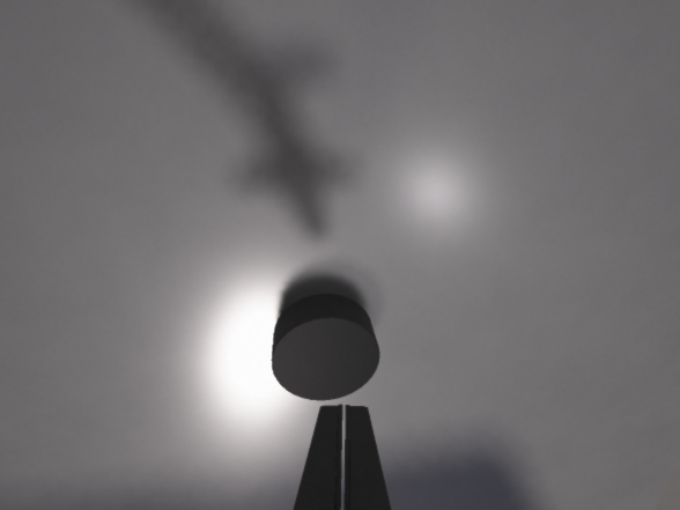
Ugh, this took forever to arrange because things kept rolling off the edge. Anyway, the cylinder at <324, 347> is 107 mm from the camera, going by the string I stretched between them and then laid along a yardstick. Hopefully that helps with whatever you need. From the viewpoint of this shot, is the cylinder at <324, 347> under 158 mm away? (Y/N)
Y
